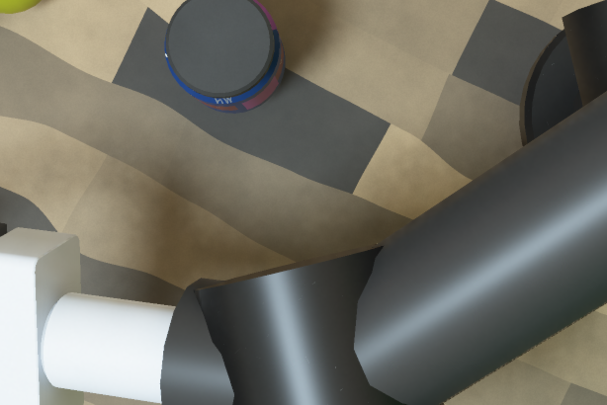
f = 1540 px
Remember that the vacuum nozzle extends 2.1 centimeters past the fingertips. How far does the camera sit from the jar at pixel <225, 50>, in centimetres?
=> 85.1
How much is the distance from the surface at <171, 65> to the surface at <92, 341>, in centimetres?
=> 17.7
